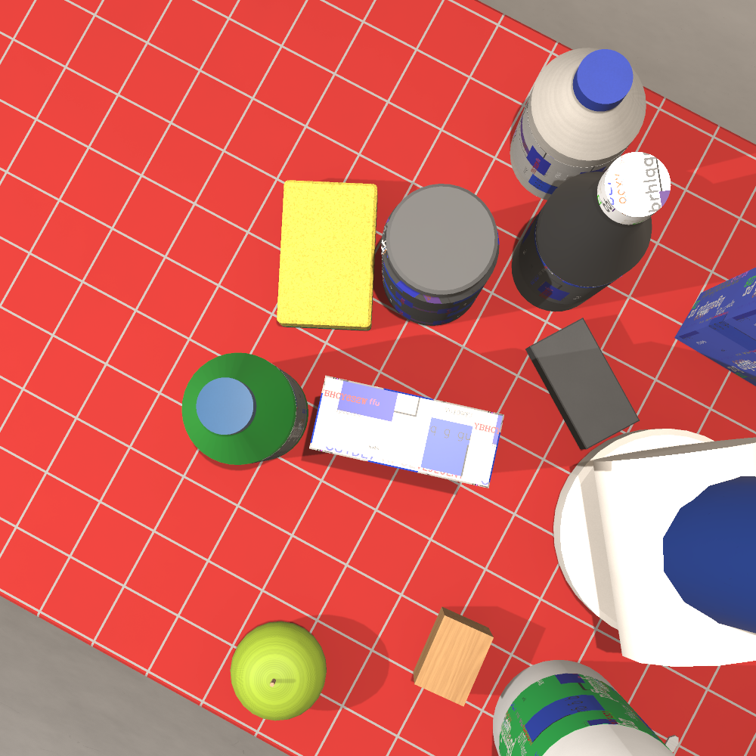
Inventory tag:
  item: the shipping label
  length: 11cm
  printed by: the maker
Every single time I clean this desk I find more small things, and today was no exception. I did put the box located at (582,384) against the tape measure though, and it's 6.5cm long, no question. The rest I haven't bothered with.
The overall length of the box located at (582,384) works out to 6.5cm.
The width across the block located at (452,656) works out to 3.2cm.
